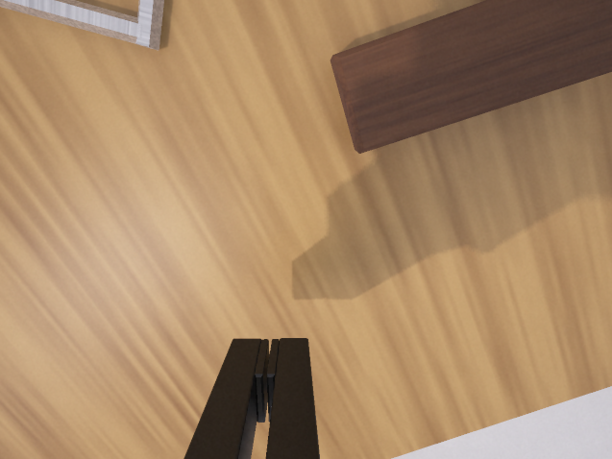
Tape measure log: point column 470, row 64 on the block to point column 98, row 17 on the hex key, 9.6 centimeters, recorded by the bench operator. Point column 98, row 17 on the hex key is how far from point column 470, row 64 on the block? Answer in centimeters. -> 9.6 centimetres
